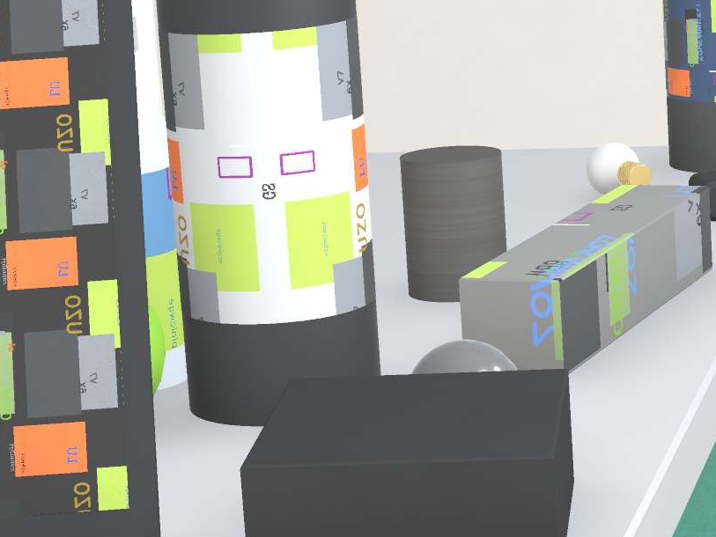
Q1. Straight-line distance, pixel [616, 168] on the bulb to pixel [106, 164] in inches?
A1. 22.9

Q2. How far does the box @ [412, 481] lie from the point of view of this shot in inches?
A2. 31.8

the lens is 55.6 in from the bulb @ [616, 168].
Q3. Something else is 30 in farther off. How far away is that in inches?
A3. 85.6

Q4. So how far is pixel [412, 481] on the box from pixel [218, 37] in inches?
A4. 9.6

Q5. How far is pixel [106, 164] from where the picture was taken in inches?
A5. 34.4

